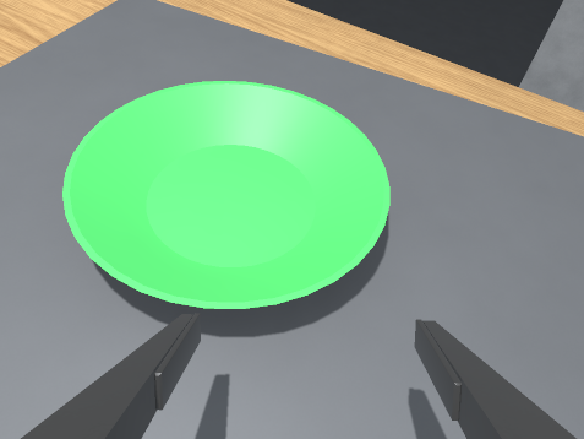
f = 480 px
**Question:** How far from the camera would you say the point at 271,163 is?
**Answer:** 27 centimeters

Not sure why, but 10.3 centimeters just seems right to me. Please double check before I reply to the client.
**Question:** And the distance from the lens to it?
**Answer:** 27 centimeters

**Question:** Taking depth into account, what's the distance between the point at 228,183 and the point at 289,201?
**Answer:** 3.5 centimeters

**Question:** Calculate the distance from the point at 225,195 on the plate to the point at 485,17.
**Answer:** 228.5 centimeters

